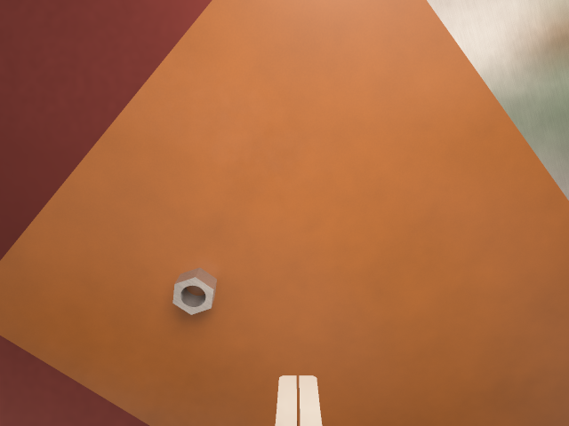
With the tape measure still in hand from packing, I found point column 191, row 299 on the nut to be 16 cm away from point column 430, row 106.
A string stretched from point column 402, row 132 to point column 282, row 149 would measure 6 cm.
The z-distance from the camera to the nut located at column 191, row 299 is 17 cm.
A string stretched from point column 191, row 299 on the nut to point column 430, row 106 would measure 16 cm.
